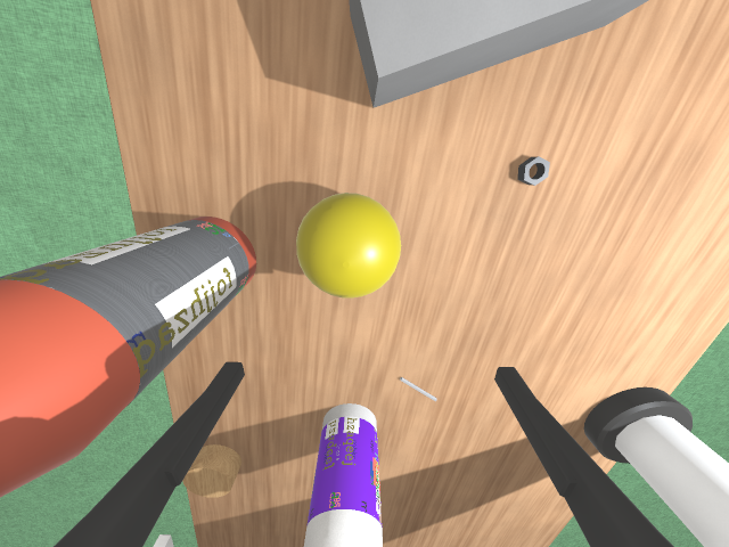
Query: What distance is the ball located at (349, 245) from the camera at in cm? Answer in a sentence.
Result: That's 13.4 centimeters.
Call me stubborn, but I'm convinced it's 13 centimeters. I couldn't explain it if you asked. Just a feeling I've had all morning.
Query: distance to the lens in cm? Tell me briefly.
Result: 13.4 centimeters.
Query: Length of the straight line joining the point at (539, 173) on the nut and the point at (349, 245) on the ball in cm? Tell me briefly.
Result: Straight line: 14.7 centimeters.
